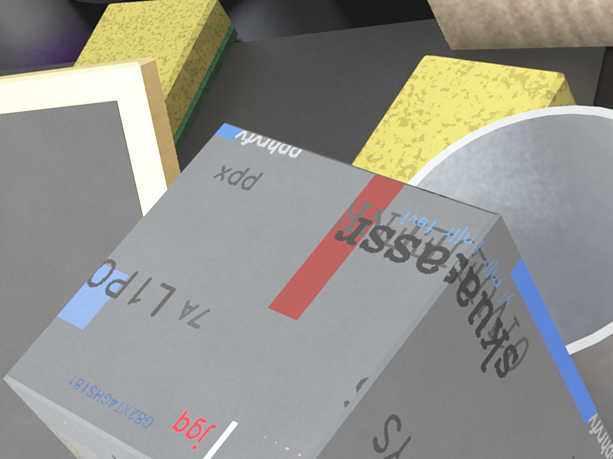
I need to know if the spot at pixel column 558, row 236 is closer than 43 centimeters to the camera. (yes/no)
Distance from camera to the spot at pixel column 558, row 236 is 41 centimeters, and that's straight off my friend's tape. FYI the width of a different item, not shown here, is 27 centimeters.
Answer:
Yes.
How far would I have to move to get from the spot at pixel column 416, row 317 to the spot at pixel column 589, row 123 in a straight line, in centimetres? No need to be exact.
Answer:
Roughly 16 centimeters.
